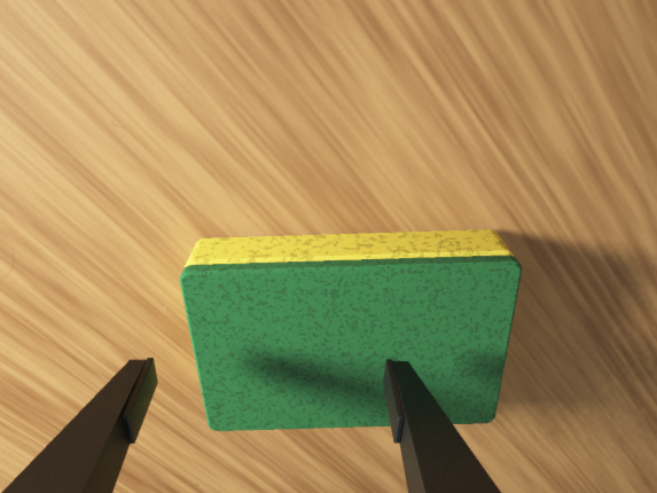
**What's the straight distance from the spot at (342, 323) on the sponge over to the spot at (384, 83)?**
about 77 millimeters

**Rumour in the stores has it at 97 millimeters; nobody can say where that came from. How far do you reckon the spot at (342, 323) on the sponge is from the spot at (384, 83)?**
about 77 millimeters

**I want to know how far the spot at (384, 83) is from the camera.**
about 147 millimeters

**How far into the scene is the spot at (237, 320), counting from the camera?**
about 155 millimeters

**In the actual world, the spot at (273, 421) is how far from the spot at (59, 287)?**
about 94 millimeters

